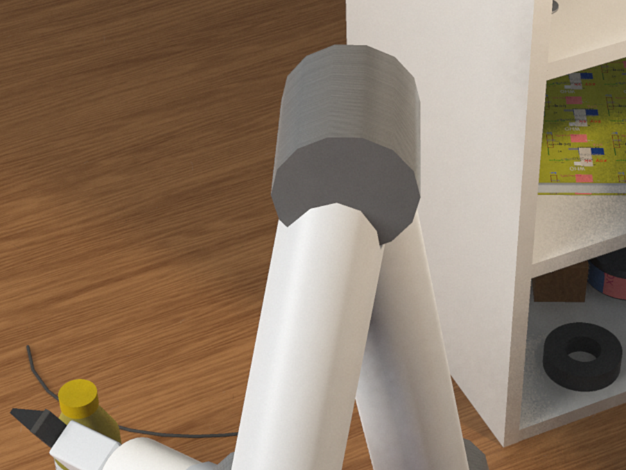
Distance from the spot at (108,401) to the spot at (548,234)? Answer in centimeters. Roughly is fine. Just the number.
43

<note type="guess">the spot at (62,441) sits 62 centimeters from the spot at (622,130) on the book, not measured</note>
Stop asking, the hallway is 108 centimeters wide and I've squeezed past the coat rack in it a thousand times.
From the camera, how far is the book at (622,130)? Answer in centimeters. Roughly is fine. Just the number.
136

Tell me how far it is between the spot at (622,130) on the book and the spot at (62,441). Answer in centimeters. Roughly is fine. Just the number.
57

